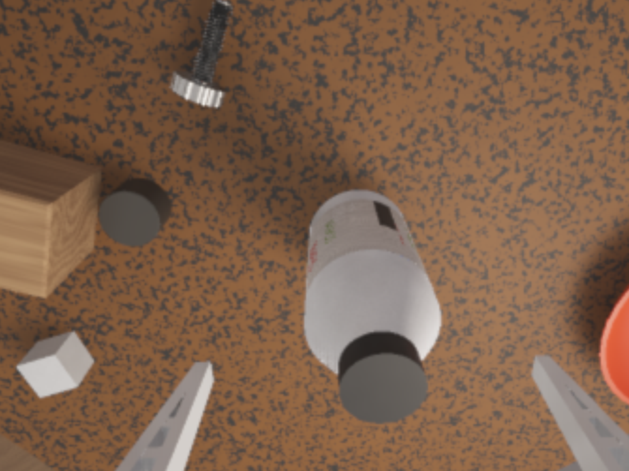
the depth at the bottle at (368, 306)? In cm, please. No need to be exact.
Seen from the camera, the bottle at (368, 306) lies at a depth of 18 cm.
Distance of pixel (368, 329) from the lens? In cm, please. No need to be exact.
The camera is separated from pixel (368, 329) by 17 cm.
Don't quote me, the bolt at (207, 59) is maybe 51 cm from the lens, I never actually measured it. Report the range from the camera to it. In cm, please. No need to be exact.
The bolt at (207, 59) sits 23 cm from the camera.
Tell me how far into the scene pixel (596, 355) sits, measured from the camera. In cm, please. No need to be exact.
Along the camera's viewing axis, pixel (596, 355) is 31 cm out.
